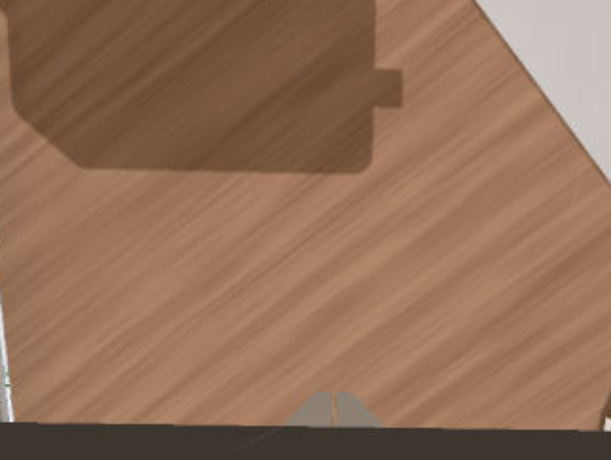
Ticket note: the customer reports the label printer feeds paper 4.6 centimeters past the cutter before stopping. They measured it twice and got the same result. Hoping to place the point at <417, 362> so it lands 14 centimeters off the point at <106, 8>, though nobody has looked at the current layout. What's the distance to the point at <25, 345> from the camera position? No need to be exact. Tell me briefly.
Maybe 31 centimeters.
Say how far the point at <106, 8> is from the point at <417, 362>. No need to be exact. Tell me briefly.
My estimate is 18 centimeters.
